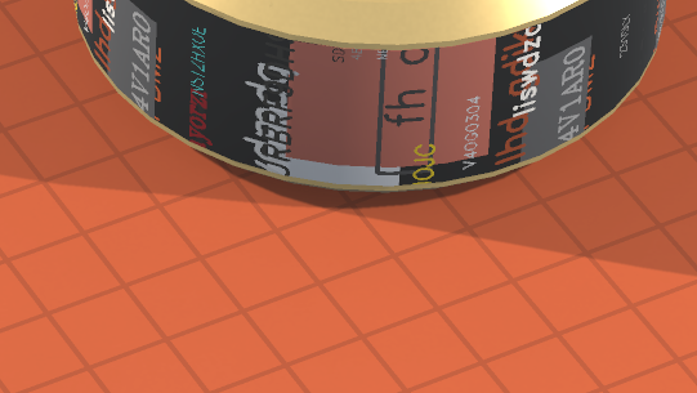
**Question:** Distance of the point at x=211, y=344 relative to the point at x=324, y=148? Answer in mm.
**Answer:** 33

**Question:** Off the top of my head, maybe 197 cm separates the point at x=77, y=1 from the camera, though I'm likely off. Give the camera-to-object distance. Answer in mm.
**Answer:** 905

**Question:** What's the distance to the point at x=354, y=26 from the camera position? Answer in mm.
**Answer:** 867

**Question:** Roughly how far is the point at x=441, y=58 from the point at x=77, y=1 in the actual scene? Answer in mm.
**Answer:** 63

